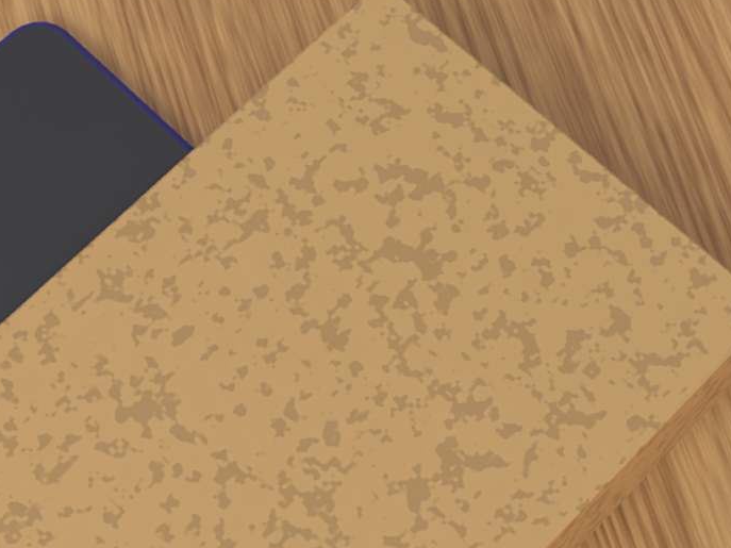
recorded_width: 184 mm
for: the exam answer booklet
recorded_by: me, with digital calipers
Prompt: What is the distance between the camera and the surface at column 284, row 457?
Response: about 440 mm

